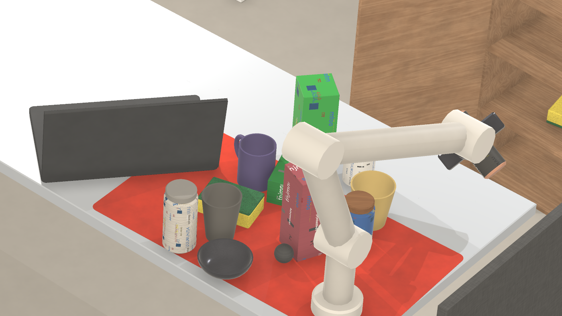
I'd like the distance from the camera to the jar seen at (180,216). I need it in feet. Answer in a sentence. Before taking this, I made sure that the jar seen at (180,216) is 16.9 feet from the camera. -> The jar seen at (180,216) sits 16.9 feet from the camera.
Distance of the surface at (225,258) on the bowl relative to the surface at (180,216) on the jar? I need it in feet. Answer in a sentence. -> Measured point to point, the surface at (180,216) on the jar and the surface at (225,258) on the bowl are 0.5 feet apart.
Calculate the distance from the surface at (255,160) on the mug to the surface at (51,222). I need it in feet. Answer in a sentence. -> The Euclidean distance from the surface at (255,160) on the mug to the surface at (51,222) measures 4 feet.
